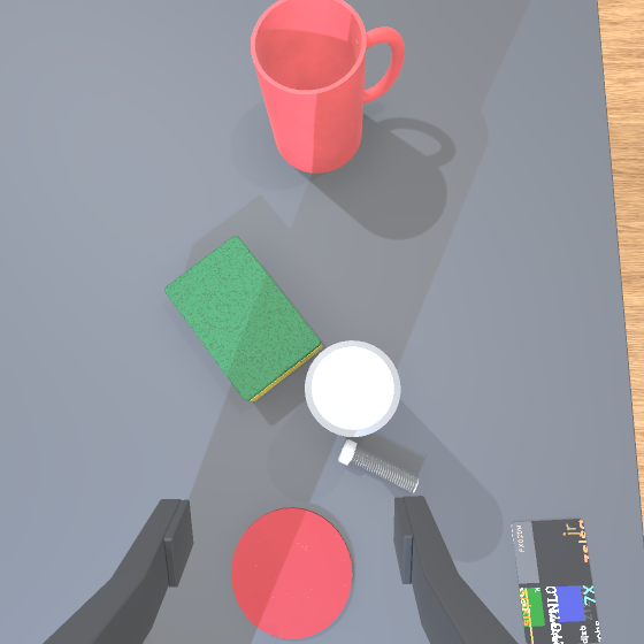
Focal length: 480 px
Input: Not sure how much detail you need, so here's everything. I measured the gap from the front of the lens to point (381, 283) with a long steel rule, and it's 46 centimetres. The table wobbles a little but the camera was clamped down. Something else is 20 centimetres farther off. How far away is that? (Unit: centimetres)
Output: 66
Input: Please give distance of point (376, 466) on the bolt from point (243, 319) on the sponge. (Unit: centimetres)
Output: 17.3
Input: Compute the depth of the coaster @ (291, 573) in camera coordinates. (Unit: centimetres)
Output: 41.5
